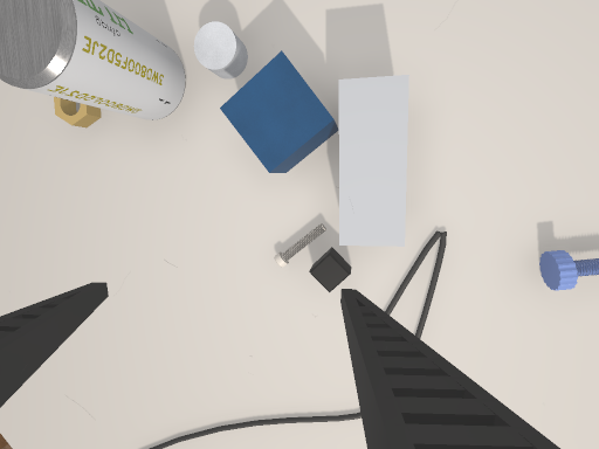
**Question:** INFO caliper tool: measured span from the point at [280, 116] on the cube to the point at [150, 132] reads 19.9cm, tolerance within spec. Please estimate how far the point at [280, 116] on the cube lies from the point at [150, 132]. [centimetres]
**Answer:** 19.9cm

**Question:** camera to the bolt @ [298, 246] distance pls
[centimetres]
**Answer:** 39.2cm

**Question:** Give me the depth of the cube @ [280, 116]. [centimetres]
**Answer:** 31cm

